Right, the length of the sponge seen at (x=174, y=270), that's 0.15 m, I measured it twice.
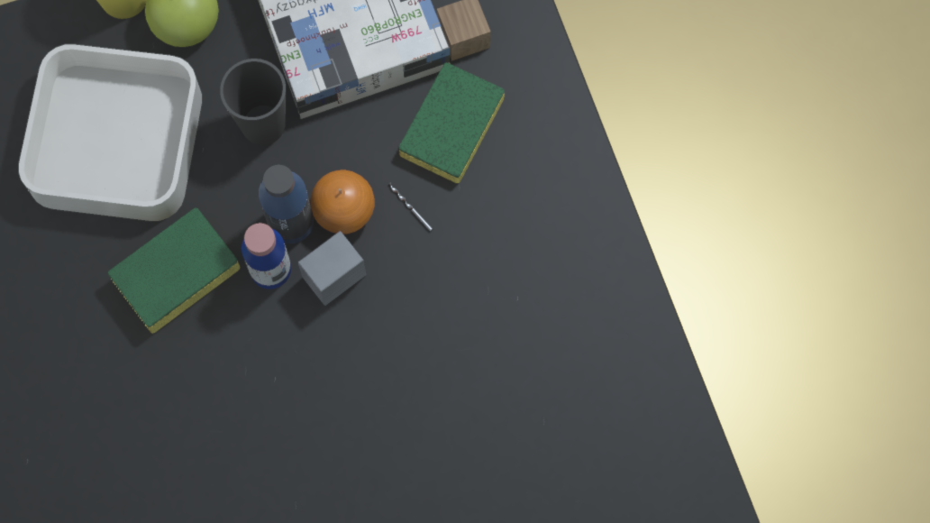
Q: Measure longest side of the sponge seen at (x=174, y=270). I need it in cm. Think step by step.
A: Real size = 15.0 cm (as stated)
No estimate is needed, so the answer is 15.0 cm.
